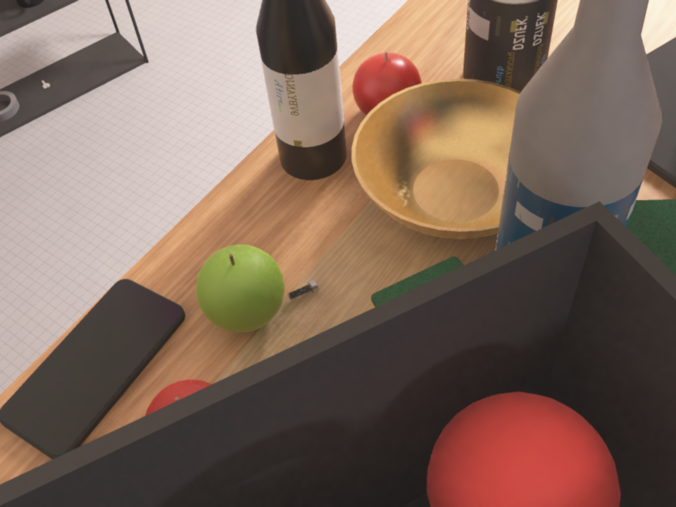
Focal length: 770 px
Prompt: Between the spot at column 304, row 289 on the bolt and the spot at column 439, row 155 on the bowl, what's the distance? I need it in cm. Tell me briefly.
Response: They're about 17.7 centimetres apart.

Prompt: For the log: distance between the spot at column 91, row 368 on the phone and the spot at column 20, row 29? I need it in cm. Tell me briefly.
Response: It's about 212.3 centimetres.

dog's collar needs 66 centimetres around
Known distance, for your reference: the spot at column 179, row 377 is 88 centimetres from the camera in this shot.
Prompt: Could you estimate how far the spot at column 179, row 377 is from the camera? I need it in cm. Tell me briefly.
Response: According to the information above, 88 centimetres.

